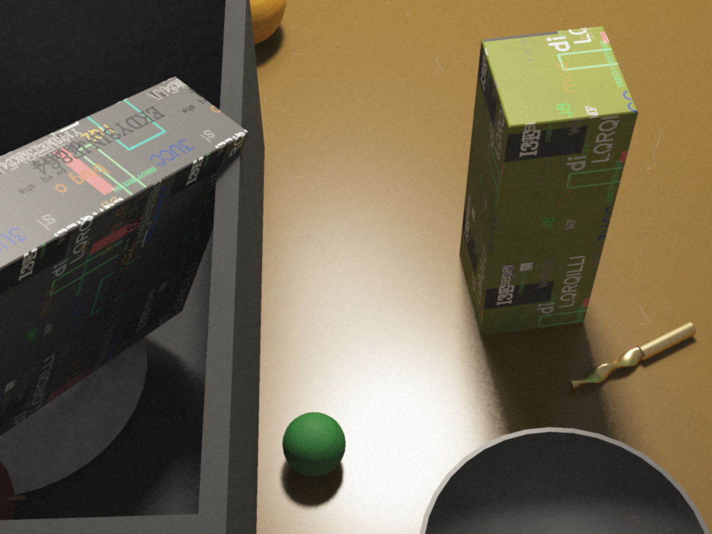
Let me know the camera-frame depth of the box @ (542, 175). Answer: 0.686 metres
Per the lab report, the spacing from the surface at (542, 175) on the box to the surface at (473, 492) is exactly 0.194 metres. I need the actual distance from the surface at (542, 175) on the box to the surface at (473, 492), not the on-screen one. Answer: 0.194 metres
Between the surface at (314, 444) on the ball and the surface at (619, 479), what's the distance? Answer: 0.186 metres
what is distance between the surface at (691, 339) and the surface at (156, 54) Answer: 0.419 metres
